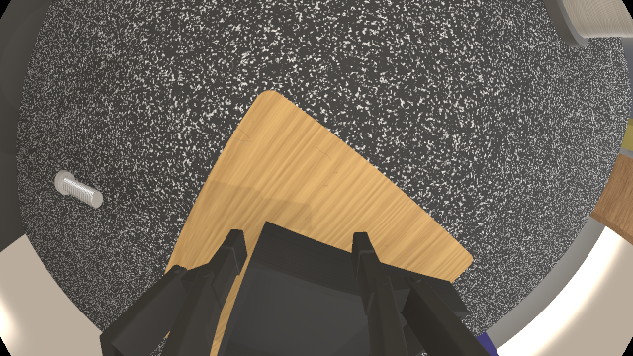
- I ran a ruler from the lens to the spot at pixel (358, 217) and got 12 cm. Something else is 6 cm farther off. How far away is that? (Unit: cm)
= 18
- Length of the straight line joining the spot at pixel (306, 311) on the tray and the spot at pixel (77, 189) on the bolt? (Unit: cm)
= 21
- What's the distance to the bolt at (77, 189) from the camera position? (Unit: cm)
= 10
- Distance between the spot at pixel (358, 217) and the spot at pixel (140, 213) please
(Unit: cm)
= 15
